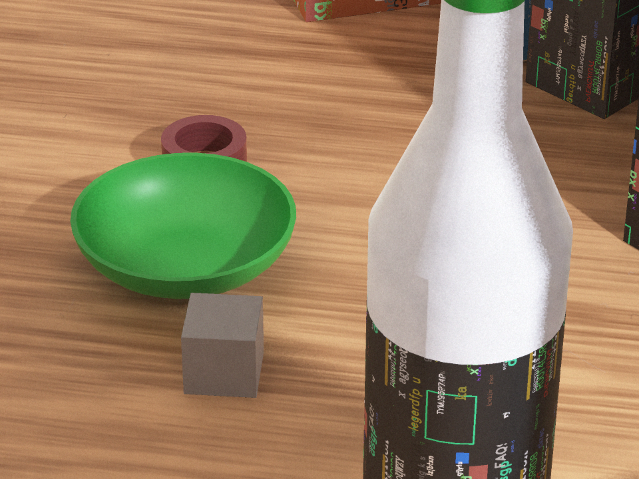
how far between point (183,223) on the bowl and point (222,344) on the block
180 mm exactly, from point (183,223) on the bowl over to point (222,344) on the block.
180 mm.

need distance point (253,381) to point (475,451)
262 mm.

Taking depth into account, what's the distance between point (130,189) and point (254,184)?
83 mm.

